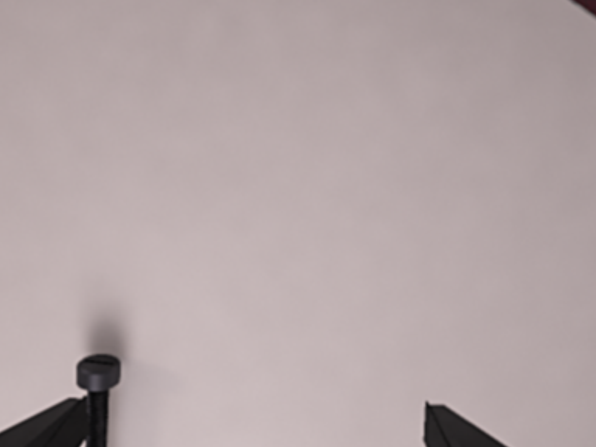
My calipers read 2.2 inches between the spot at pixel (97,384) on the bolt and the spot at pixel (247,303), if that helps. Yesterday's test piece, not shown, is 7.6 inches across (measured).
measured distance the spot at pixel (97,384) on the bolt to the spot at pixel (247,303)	2.2 inches
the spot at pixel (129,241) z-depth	6.5 inches
